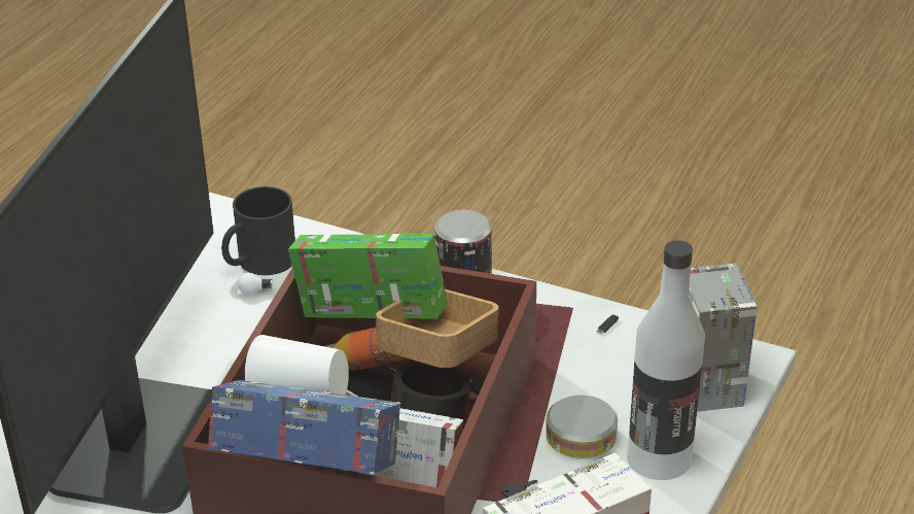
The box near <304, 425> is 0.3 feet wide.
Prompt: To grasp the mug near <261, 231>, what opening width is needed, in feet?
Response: 0.3 feet

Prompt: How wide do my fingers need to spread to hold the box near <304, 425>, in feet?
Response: No need to estimate: it's 0.3 feet.

